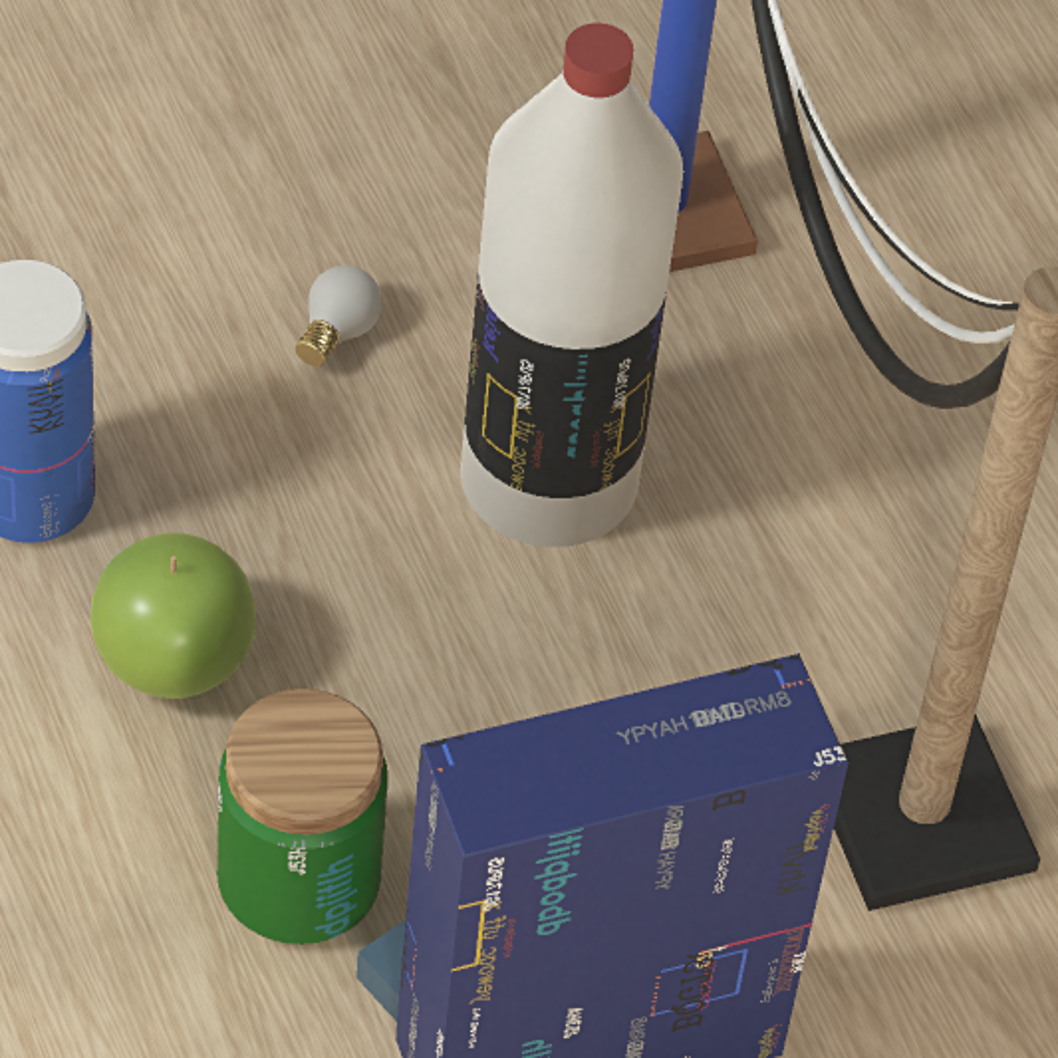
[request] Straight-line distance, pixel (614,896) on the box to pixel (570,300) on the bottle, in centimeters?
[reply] 31cm
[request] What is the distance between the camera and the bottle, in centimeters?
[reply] 199cm
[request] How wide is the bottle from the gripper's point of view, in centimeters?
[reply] 9cm
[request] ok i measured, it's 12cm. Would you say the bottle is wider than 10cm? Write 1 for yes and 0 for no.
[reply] 1
